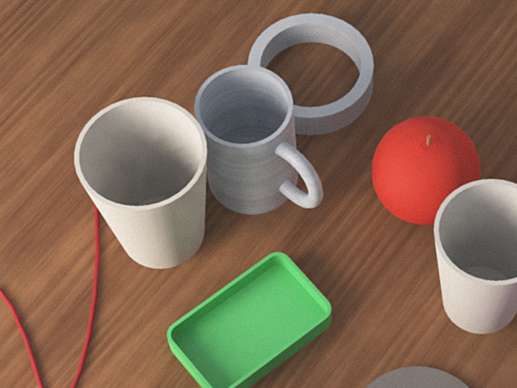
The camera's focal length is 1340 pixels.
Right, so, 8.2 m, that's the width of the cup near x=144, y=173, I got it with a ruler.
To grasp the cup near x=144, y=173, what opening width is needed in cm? About 8.2 cm, going by the photo. Is 8.2 m a typo?
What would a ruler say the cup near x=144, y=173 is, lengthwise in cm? Approximately 11.9 cm
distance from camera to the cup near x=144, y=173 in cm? Approximately 94.8 cm
